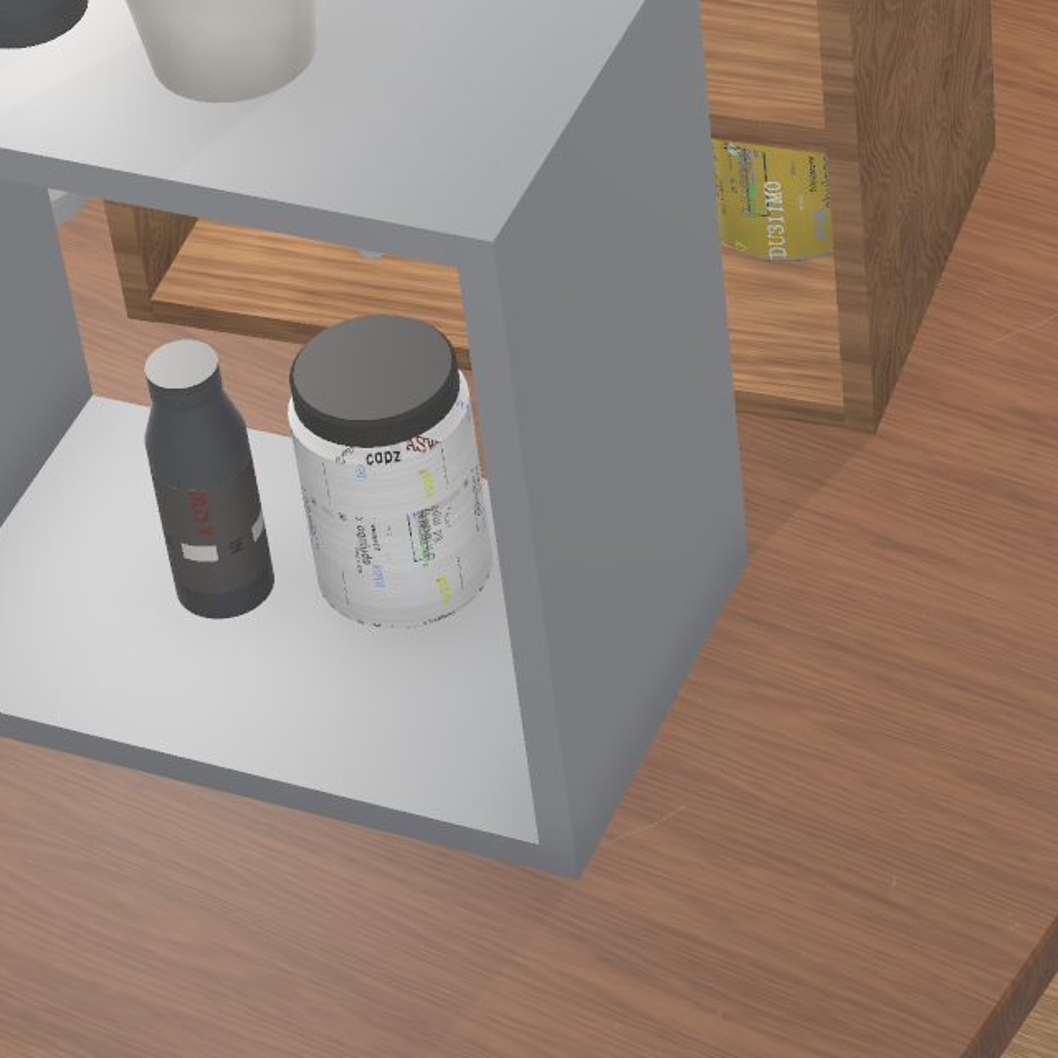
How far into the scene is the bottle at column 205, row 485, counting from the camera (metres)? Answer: 1.83 metres
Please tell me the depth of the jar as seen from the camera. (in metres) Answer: 1.8 metres
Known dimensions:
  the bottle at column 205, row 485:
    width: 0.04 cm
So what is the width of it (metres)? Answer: That 0.04 cm doesn't fit this picture. I'd estimate 0.04 metres.
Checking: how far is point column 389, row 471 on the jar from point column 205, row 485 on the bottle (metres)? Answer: 0.08 metres
